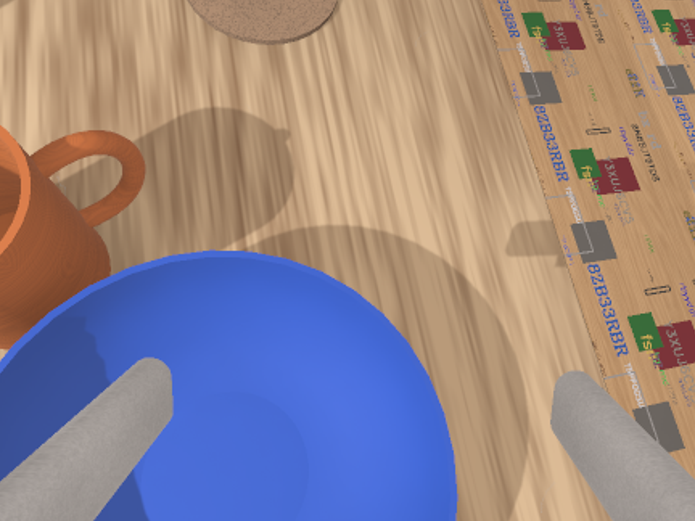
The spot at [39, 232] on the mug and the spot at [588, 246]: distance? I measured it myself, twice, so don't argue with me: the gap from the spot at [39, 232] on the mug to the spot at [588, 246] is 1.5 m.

1.5 m

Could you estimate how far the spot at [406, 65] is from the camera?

0.459 m

